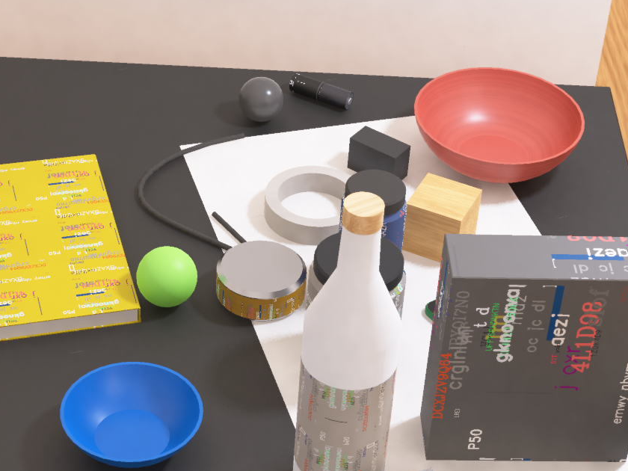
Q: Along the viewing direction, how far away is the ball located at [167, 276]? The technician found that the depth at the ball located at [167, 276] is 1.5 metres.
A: 1.5 metres
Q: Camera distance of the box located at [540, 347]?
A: 1.33 metres
